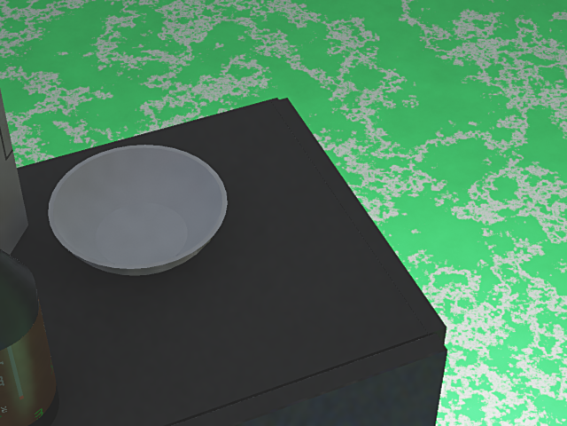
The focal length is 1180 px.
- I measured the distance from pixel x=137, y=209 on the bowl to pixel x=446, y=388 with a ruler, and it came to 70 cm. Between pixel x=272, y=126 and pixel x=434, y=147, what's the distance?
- Straight line: 87.3 cm.
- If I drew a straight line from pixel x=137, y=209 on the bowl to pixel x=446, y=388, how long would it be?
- Based on your figure, 70 cm.
